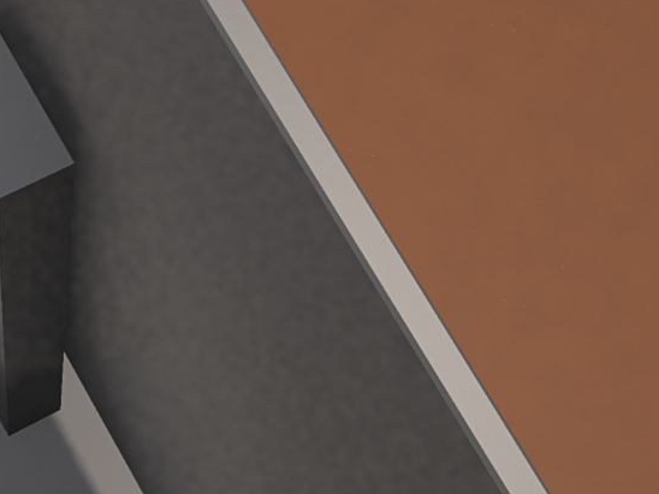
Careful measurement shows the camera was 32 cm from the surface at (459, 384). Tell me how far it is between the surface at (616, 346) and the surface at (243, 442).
about 135.3 cm
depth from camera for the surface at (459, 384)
32 cm
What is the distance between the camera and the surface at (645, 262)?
about 183.1 cm
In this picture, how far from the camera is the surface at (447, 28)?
about 189.2 cm
